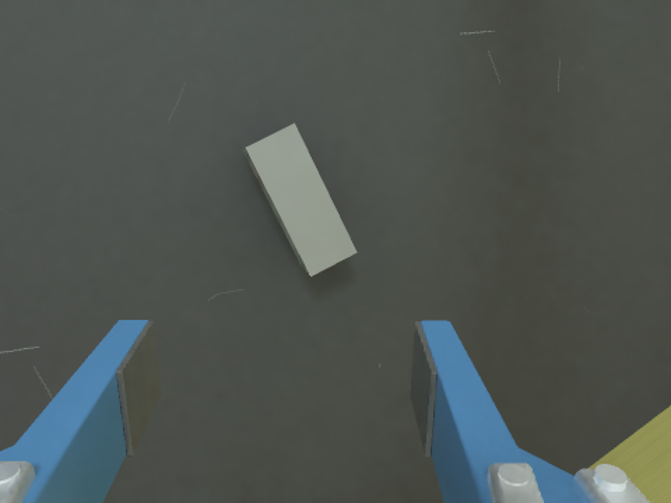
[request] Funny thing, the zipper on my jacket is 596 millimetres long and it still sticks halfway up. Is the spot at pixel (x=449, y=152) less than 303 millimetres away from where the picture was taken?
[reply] No.
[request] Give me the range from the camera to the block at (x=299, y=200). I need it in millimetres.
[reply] Looks like 351 millimetres.
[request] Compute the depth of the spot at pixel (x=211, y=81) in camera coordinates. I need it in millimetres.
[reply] Roughly 379 millimetres from the viewpoint.
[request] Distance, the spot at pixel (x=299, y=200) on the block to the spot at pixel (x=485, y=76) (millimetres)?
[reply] My estimate is 167 millimetres.
